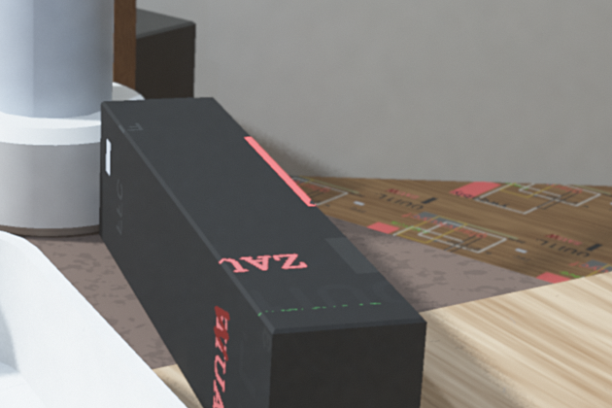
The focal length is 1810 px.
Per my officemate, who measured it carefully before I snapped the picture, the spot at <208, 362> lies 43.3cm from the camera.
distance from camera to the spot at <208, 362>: 43.3cm.
